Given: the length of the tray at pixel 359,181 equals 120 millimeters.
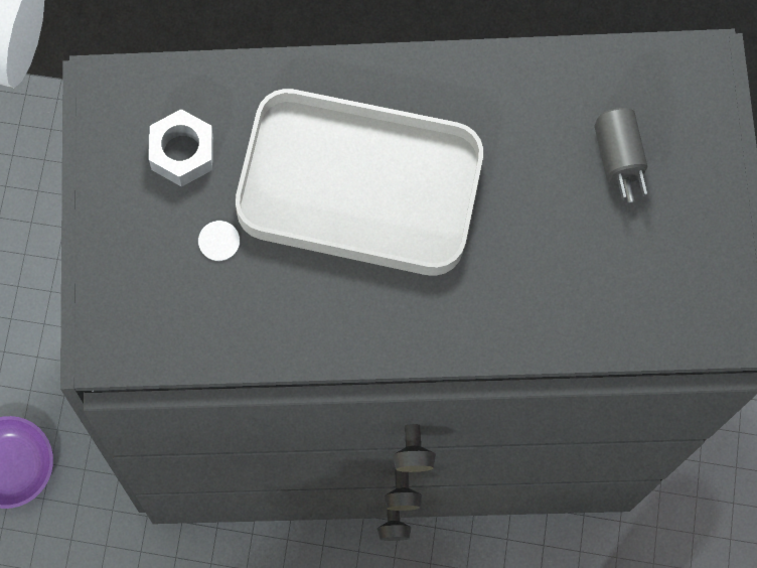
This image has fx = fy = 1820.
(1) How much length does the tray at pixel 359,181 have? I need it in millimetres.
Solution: 120 millimeters
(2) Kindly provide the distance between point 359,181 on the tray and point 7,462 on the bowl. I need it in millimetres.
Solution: 497 millimeters
